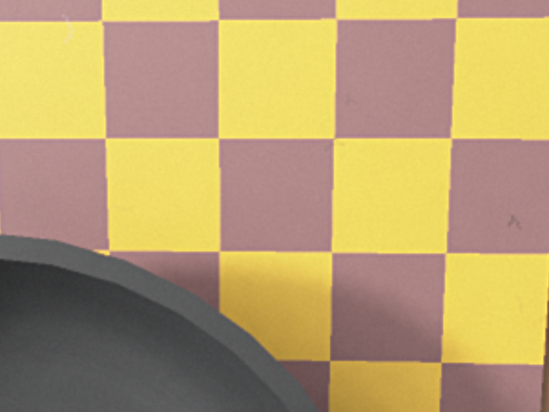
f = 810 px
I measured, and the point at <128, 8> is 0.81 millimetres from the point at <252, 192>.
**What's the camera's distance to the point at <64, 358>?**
~114 millimetres

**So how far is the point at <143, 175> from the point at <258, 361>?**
~35 millimetres

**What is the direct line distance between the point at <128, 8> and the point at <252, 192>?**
Roughly 31 millimetres. The 0.81 millimetres figure must have the wrong number or unit.

